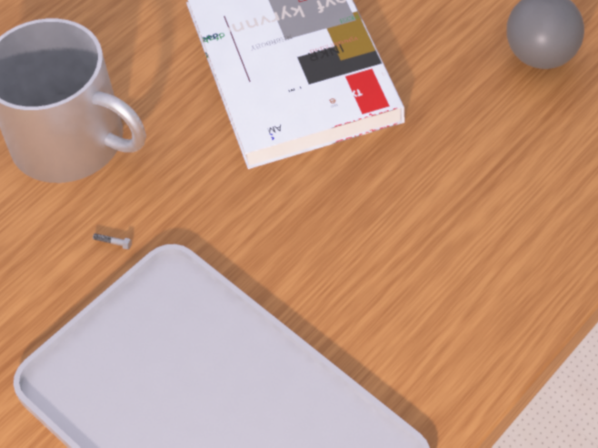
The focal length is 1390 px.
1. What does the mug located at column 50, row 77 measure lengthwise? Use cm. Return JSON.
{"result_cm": 12.4}
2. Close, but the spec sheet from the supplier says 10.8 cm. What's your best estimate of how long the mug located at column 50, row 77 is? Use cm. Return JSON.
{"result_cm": 10.8}
